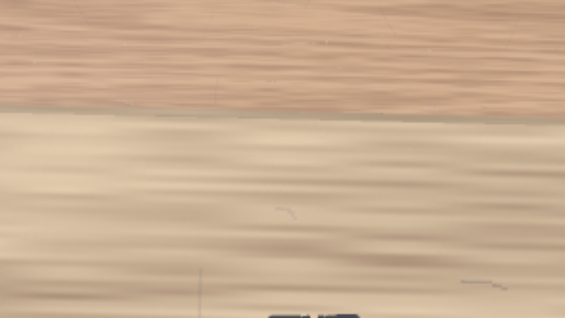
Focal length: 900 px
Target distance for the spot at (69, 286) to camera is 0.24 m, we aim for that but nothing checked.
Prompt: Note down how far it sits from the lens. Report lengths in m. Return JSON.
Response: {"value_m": 0.197}

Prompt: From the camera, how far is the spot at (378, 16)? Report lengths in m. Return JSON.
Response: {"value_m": 0.808}

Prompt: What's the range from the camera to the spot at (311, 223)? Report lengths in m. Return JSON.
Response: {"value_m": 0.196}

